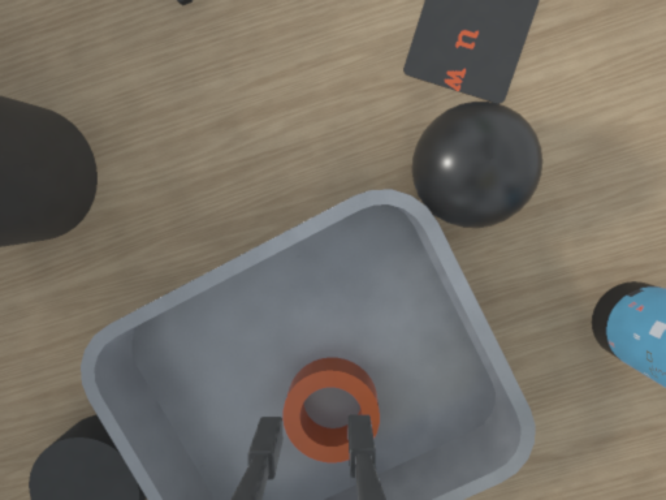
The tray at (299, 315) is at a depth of 9.8 inches.
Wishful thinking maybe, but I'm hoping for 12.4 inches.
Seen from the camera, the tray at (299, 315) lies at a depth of 9.8 inches.
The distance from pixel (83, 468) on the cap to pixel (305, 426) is 4.6 inches.
